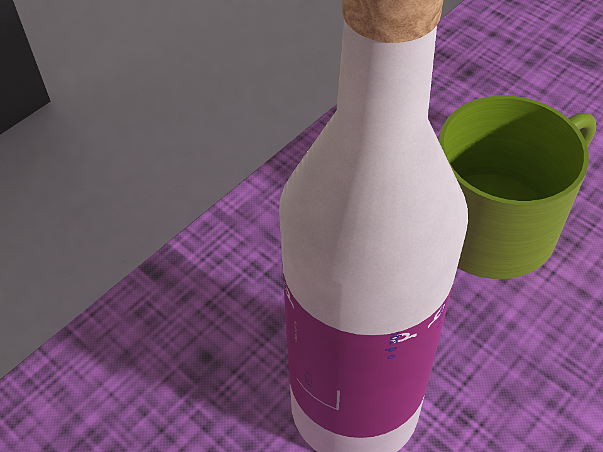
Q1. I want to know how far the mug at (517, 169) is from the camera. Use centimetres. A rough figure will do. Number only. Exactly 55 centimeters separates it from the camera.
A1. 55

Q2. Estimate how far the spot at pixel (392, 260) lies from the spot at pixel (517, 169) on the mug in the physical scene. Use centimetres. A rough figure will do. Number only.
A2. 29

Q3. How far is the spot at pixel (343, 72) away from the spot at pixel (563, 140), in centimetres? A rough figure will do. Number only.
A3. 29

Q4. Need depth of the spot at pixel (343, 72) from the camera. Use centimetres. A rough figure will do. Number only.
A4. 25

